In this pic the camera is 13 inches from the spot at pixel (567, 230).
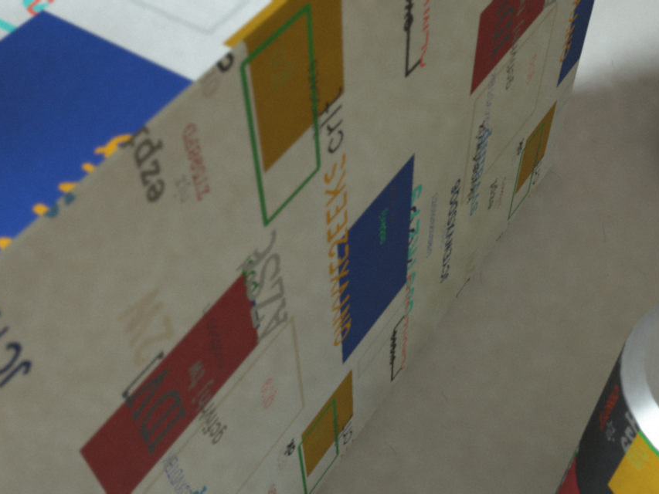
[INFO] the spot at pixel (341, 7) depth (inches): 6
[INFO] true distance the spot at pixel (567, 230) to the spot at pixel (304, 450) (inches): 6
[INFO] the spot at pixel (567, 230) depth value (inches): 13
